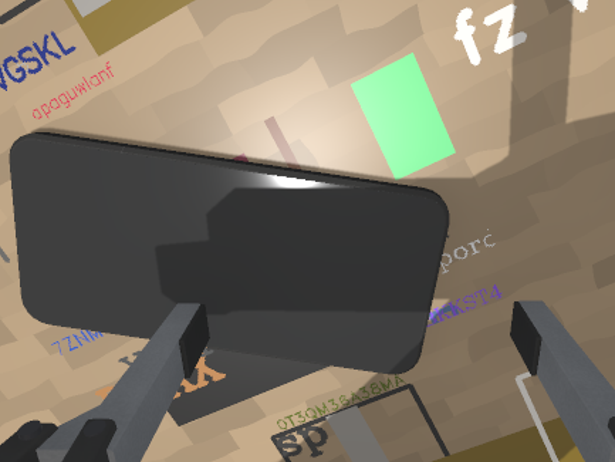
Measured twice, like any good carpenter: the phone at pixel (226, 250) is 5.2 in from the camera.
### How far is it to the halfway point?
2.6 in

